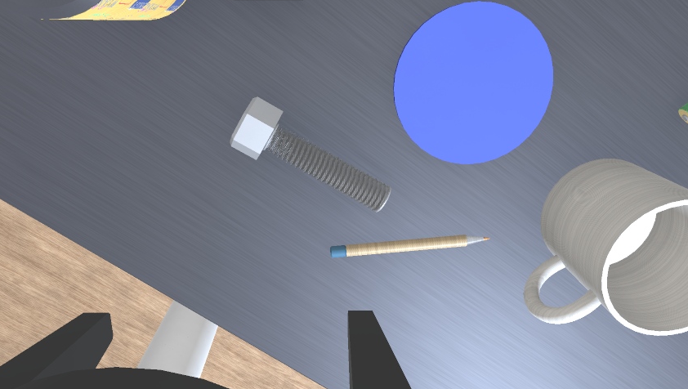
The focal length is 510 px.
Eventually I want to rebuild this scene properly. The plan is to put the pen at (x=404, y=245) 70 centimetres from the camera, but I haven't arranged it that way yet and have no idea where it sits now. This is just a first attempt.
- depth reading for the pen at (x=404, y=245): 36 centimetres
